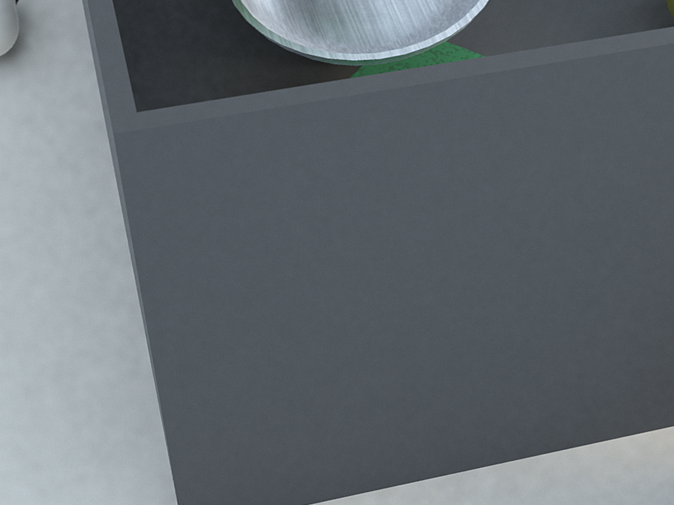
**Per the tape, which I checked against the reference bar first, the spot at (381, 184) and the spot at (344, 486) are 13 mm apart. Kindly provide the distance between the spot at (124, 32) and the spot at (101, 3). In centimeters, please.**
27.4 centimetres

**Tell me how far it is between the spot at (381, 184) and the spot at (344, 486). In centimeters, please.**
13 mm can't be right. It looks like about 13.4 centimetres.

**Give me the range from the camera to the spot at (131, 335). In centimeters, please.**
45.9 centimetres

